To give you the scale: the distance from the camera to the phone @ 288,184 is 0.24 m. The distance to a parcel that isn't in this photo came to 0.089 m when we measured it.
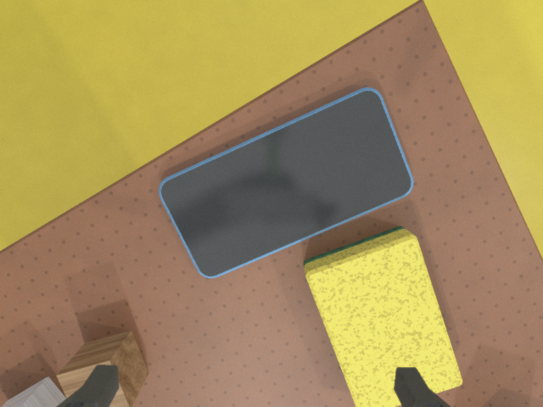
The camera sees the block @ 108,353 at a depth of 0.244 m.
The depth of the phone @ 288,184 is 0.24 m.
